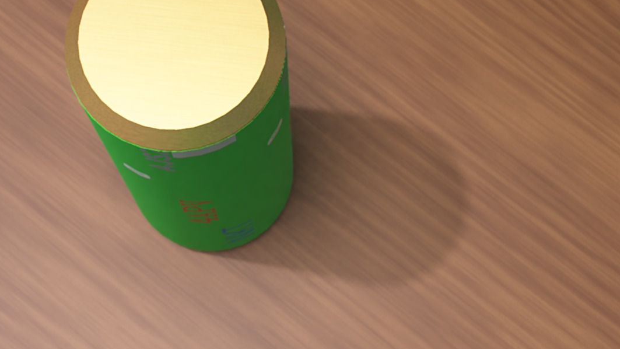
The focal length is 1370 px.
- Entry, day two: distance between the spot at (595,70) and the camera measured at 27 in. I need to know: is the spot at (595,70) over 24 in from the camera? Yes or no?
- yes
